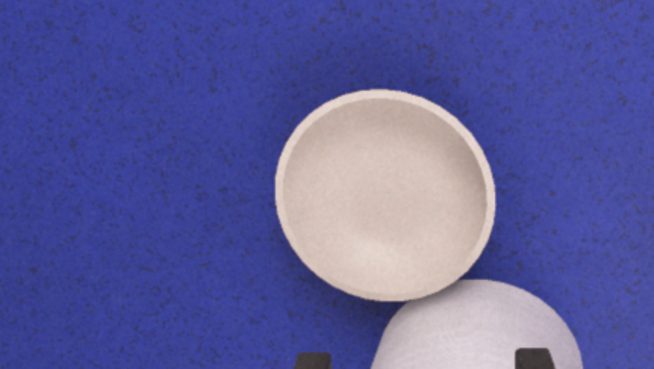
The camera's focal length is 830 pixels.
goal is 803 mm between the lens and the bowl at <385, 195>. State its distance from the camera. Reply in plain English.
In camera coordinates, the bowl at <385, 195> has a depth of 331 mm.
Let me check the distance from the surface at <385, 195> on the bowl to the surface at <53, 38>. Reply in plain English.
The distance from the surface at <385, 195> on the bowl to the surface at <53, 38> is 148 mm.
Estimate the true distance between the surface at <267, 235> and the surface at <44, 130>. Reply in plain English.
Between the surface at <267, 235> and the surface at <44, 130>, the distance is 103 mm.
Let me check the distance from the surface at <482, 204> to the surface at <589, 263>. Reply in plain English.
In the real scene, the surface at <482, 204> and the surface at <589, 263> are separated by 55 mm, point to point.
